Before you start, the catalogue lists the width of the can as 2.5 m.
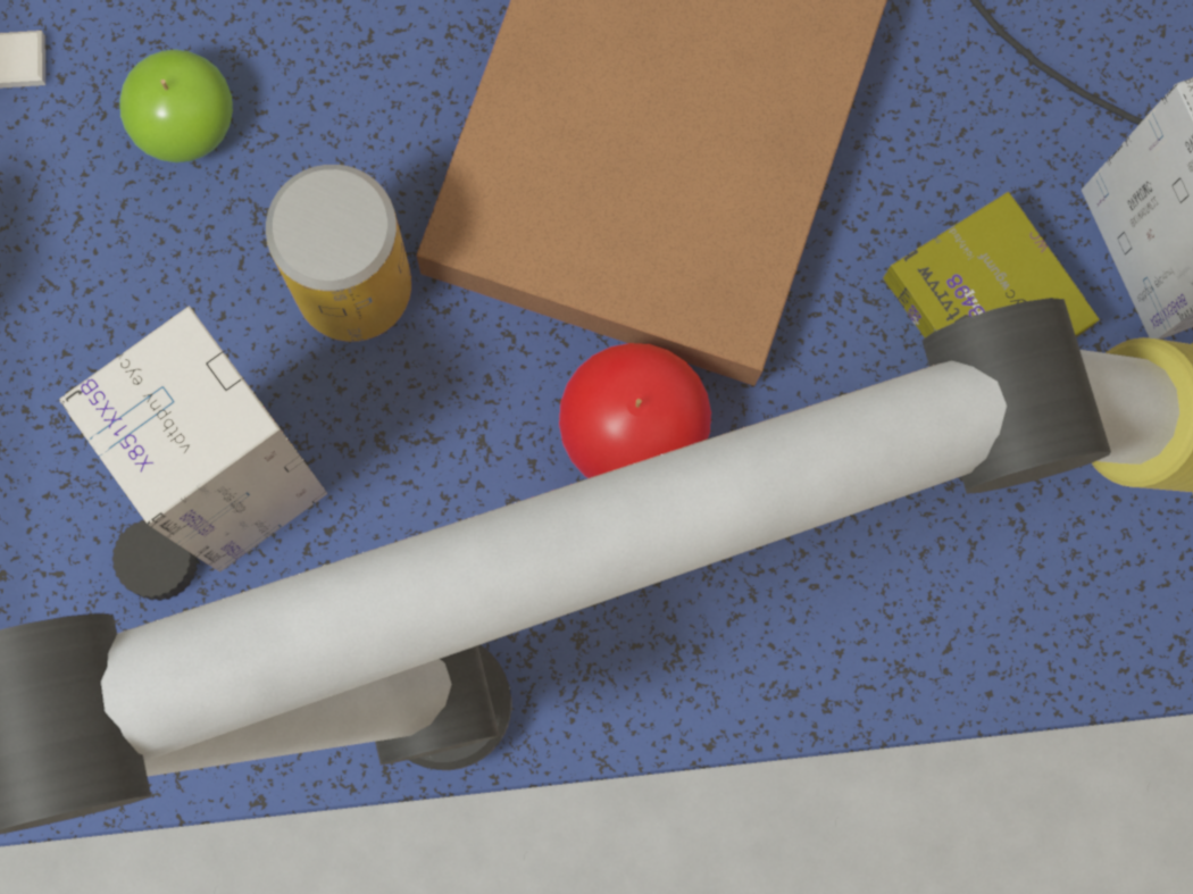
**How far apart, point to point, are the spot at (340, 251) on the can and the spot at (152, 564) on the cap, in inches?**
8.2 in.

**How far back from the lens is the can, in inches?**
38.4 in.

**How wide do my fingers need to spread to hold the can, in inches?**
It looks closer to 2.5 in, so I'd double-check that 2.5 m.

